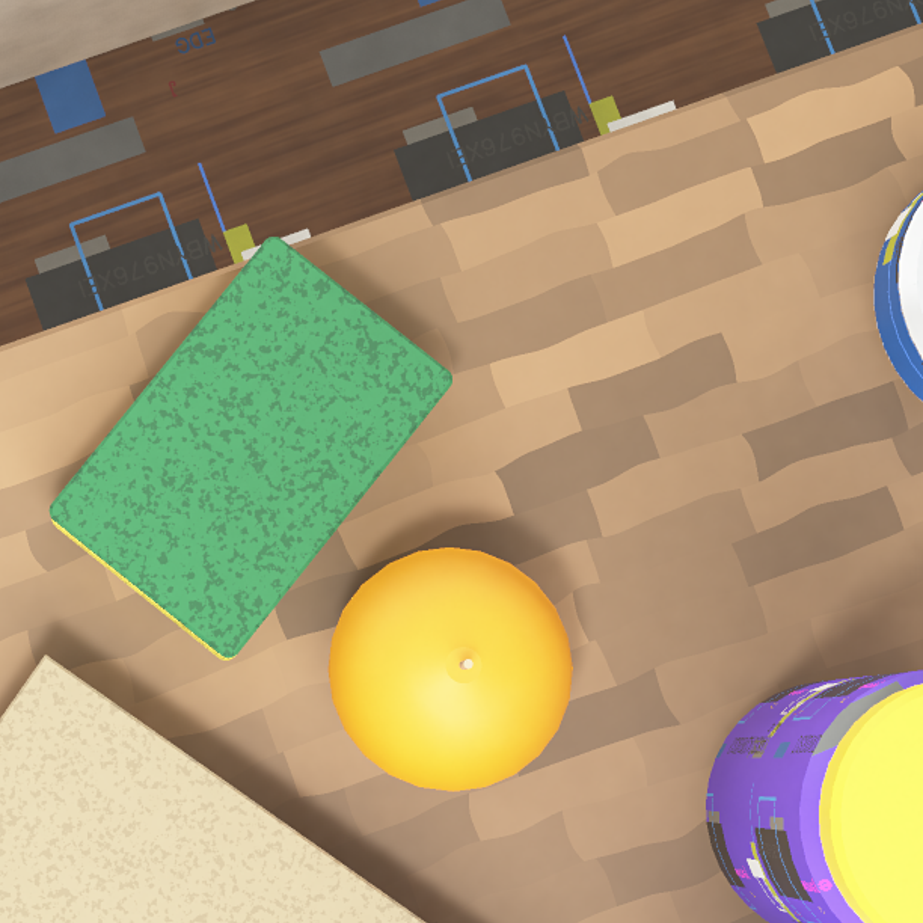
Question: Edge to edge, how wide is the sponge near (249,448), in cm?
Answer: 6.8 cm

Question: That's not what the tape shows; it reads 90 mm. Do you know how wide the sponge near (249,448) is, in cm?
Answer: You said it's 9 cm.

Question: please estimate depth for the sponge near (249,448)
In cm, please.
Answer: 100.1 cm.

